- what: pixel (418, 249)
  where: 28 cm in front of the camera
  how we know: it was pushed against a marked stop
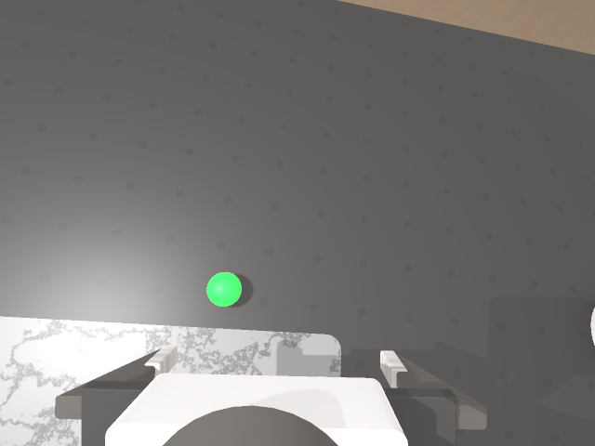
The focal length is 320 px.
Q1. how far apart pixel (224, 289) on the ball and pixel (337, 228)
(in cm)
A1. It comes to 11 cm.

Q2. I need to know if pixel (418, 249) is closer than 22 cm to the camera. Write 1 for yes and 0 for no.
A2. 0

